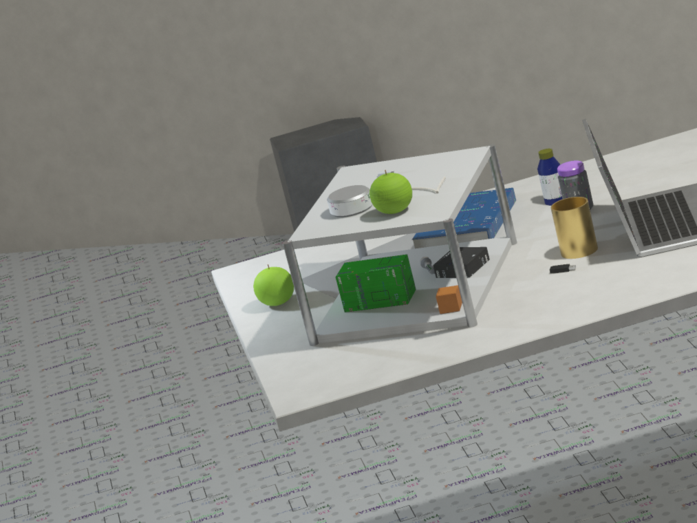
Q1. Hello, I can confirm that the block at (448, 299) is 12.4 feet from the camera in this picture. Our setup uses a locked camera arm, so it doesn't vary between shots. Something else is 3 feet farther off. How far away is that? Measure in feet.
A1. 15.4 feet

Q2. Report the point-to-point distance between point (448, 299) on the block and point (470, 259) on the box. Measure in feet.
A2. ~0.6 feet

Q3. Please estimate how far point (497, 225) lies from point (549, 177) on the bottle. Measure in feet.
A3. ~0.5 feet

